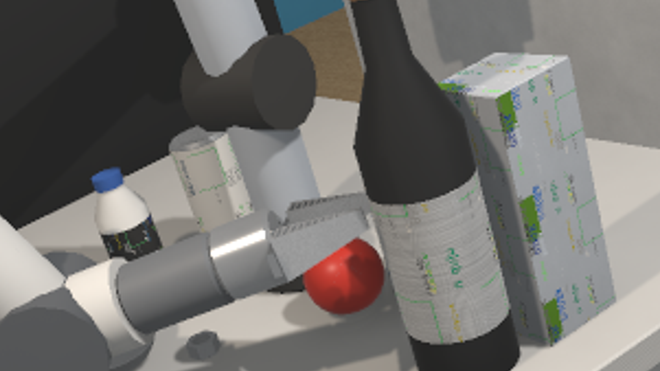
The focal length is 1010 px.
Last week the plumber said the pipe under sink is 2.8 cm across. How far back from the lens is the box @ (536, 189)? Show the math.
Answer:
Actual size: about 7.7 cm
Endpoints: (487, 210), (590, 178)
Apparent size = sqrt((590 - 487)^2 + (210 - 178)^2) = 108 px
Depth = focal length * actual size / apparent size = 1010 * 7.7 / 108 = 72.0 cm
